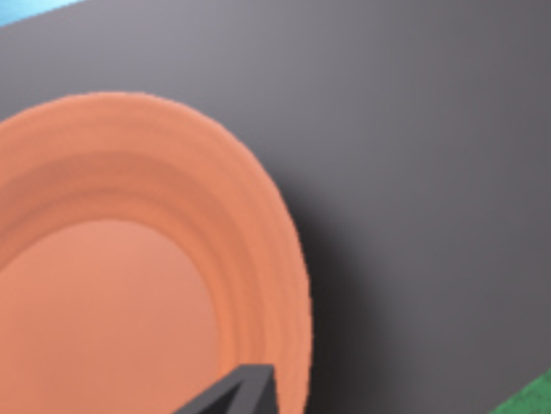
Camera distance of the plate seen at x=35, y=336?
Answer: 36.7 centimetres or so.
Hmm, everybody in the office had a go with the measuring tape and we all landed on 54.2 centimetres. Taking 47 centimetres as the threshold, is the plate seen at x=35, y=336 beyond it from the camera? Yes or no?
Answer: yes
